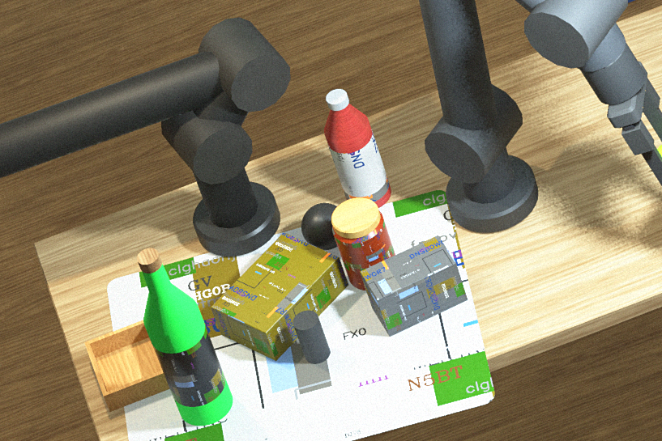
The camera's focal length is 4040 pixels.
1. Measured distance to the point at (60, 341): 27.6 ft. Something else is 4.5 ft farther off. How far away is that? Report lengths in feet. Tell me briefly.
Going by the figure you gave, it's 32.1 ft.
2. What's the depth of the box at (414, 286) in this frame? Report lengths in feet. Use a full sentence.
Measured from the camera, the box at (414, 286) is 22.6 ft away.
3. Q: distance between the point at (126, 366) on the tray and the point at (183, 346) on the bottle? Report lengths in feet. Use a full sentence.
The point at (126, 366) on the tray and the point at (183, 346) on the bottle are 1 ft apart.
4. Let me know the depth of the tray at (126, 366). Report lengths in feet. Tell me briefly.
The depth of the tray at (126, 366) is 23.1 ft.
